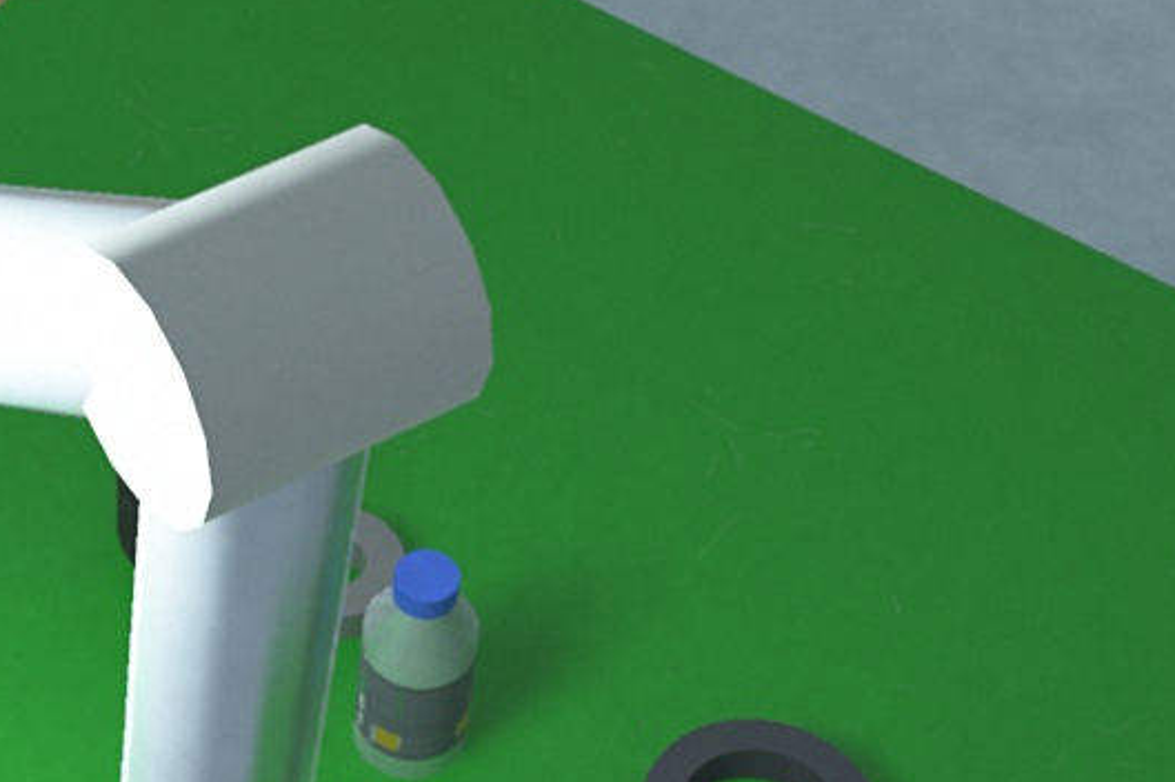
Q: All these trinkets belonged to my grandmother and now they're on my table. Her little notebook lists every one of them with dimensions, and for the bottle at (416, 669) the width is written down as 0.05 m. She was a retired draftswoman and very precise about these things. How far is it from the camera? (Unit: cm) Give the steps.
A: True size = 5.0 cm (from the question)
Endpoints: (361, 657), (471, 671)
Size in pixels = sqrt((471 - 361)^2 + (671 - 657)^2) = 111 px
Focal length: about 3240 px
Depth = focal length * true size / size in pixels = 3240 * 5.0 / 111 = 145.9 cm
